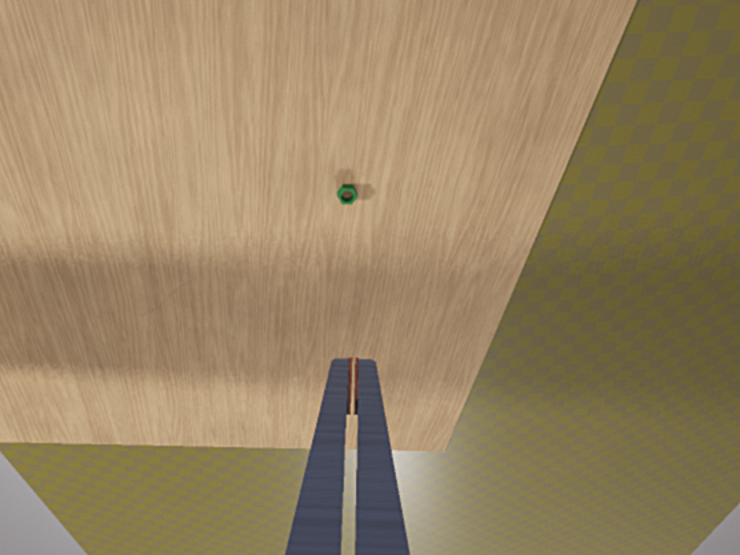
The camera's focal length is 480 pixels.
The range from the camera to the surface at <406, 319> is 12.5 inches.
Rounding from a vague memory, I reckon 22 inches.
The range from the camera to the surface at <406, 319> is 12.5 inches.
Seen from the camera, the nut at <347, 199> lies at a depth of 10 inches.
